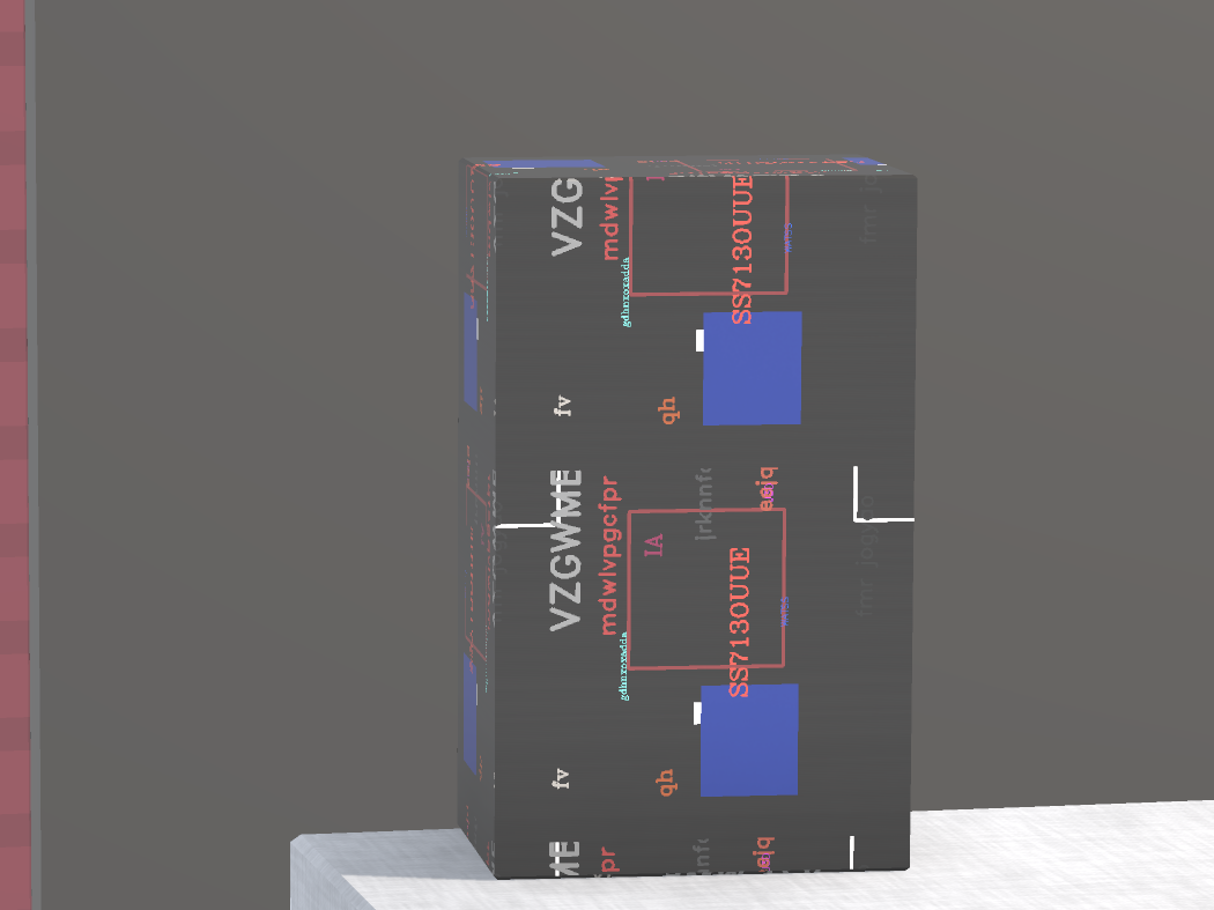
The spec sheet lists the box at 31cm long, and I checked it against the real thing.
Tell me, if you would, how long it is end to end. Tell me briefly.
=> 31cm.
